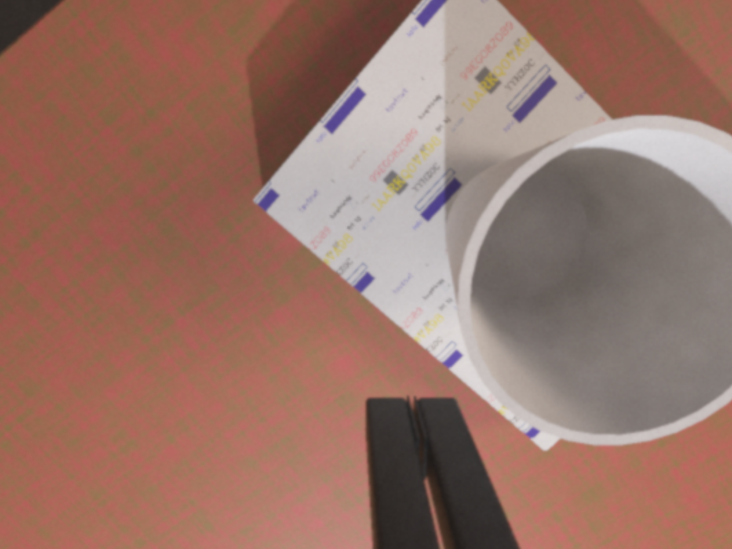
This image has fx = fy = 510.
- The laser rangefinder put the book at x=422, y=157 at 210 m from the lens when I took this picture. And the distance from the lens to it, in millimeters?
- 210 m can't be right. It looks like about 206 mm.
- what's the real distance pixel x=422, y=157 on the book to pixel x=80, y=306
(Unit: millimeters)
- approximately 177 mm
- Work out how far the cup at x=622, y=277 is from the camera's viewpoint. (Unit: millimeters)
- approximately 189 mm
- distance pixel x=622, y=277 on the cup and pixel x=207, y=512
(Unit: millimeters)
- approximately 235 mm
